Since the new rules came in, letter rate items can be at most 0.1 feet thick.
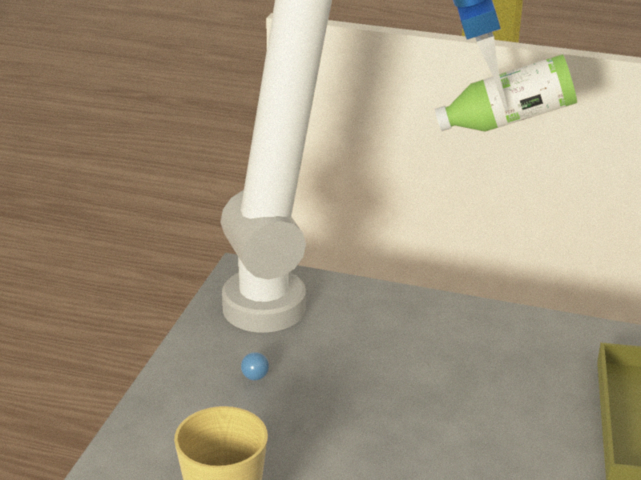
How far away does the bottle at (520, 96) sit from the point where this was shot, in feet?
Roughly 4.8 feet from the viewpoint.
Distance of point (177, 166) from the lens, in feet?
That's 10.9 feet.
